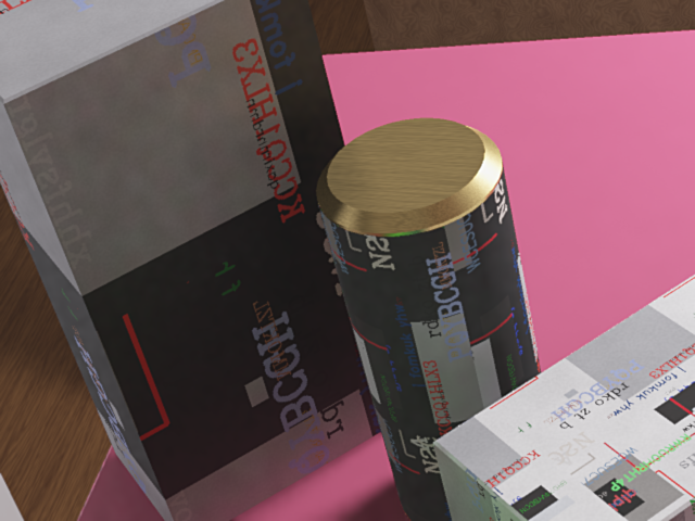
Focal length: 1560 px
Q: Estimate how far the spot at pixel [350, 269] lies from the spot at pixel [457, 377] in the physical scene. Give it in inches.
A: About 1.8 inches
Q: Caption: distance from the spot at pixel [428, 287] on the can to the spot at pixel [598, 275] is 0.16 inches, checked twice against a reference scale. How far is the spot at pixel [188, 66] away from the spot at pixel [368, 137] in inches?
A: About 2.2 inches
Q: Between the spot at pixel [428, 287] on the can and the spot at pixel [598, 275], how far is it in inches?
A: That 0.16 inches doesn't fit this picture. I'd estimate 7 inches.
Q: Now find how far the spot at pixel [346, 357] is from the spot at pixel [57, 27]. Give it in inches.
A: About 5.9 inches
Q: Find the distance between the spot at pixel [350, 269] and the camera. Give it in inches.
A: About 17.2 inches
